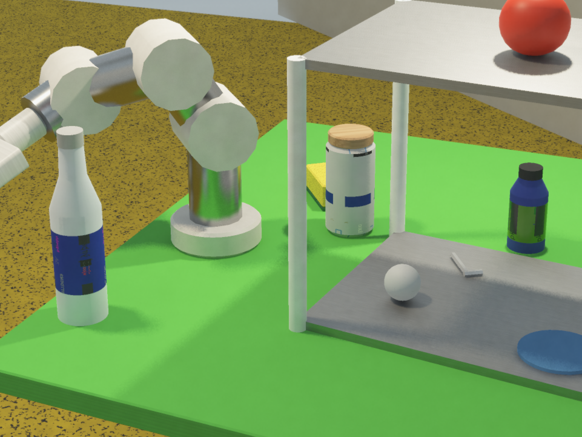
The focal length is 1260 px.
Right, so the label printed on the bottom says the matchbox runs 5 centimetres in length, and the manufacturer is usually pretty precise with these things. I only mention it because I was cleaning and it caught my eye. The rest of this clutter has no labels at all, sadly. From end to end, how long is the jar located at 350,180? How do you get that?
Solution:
Depth ≈ 166.3 cm
Edge pixels: (350, 123), (350, 237)
Size in pixels = 237 - 123 = 114 px
Physical size = depth × size in pixels / focal length = 166.3 × 114 / 1260 = 15.0 cm
